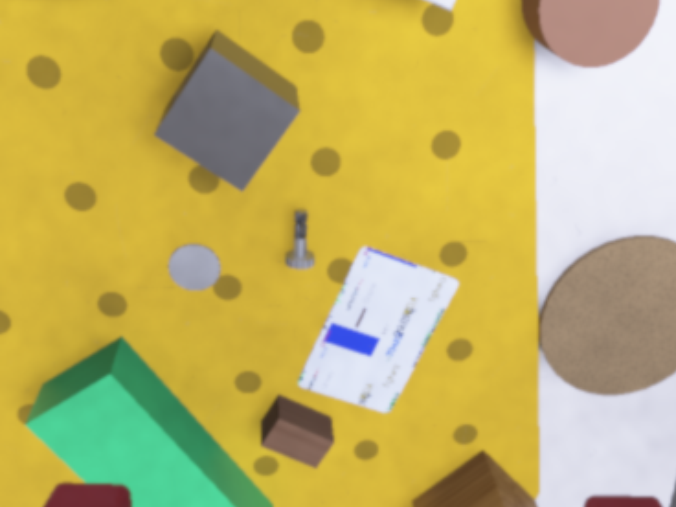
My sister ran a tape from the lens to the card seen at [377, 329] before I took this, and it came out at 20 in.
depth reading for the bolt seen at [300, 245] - 18 in.
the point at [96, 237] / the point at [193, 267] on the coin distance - 2 in.
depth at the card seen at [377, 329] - 20 in.
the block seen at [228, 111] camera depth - 16 in.
